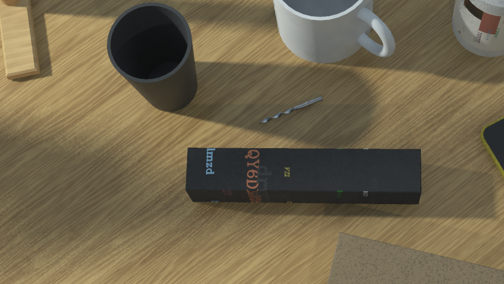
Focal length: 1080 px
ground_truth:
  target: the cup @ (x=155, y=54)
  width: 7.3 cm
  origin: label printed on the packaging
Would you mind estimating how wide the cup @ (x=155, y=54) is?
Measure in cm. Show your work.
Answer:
Real span = 7.3 cm (your figure)
Answer: 7.3 cm
